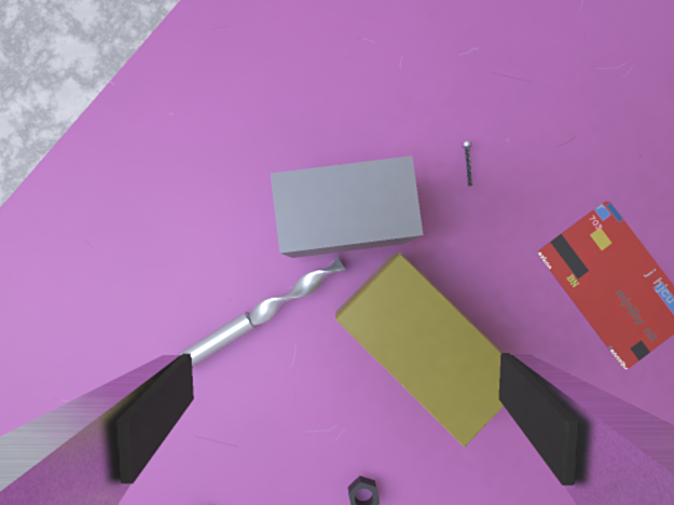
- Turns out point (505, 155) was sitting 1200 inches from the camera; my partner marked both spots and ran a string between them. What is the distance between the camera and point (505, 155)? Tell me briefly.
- It looks closer to 10.4 inches, so I'd double-check that 1200 inches.
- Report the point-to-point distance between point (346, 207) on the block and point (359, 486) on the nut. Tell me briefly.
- About 6.1 inches, straight-line.
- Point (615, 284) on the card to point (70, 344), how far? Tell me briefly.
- Roughly 12.7 inches.
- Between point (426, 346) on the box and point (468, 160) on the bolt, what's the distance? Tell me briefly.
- 4.5 inches
